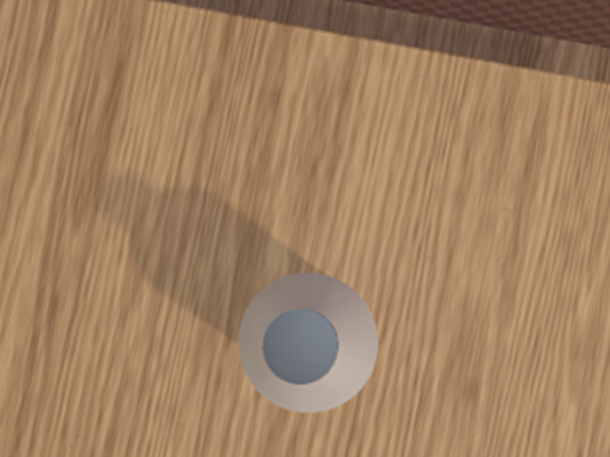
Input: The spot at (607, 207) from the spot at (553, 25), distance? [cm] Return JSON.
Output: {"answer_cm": 83}
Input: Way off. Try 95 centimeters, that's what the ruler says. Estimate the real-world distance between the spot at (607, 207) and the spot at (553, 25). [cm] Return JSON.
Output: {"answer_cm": 95}
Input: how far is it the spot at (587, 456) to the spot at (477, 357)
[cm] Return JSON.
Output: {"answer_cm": 10}
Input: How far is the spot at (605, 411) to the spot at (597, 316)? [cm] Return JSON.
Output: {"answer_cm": 6.5}
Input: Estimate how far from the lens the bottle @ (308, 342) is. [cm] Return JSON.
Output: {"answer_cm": 36.1}
